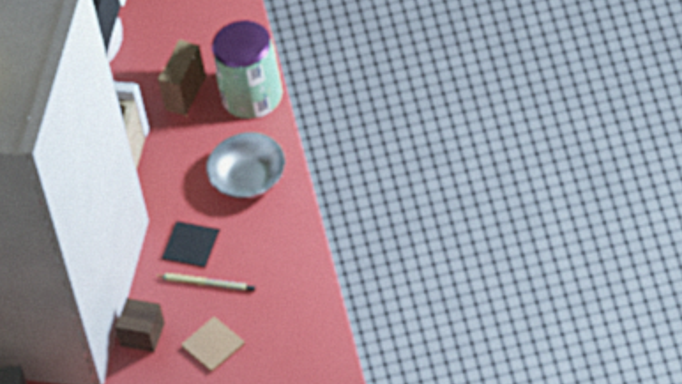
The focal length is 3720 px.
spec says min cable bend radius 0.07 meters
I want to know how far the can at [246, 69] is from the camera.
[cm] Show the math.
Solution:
Physical size ≈ 6.8 cm
Edge pixels: (218, 74), (273, 63)
Size in the image = √((273 − 218)² + (74 − 63)²) = 56 px
Distance = focal length × physical size / size in the image = 3720 × 6.8 / 56 = 451.7 cm
